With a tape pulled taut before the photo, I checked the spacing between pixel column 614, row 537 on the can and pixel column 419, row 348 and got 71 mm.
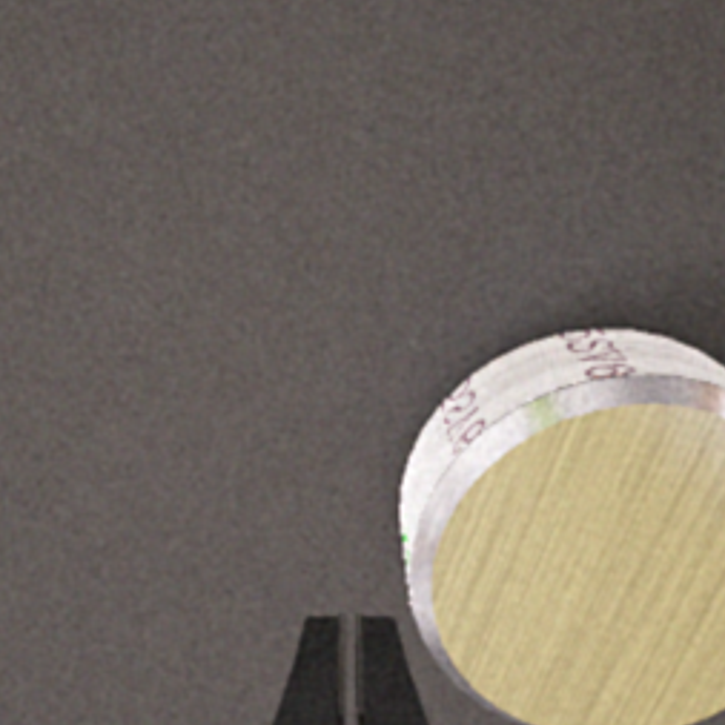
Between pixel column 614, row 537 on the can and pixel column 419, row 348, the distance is 71 mm.
